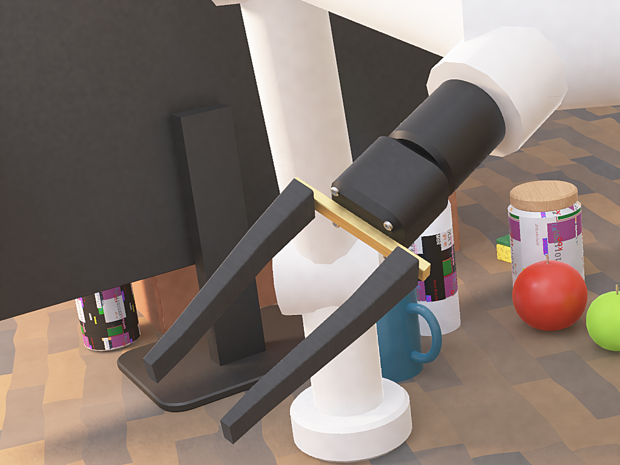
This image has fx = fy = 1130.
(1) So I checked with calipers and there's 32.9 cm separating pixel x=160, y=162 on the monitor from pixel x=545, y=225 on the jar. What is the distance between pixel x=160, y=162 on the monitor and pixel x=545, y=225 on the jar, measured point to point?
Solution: It comes to 32.9 cm.
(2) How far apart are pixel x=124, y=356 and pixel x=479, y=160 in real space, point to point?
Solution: 56.8 cm
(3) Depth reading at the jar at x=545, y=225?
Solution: 95.5 cm.
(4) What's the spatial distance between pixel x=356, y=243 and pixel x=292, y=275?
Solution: 4.7 cm
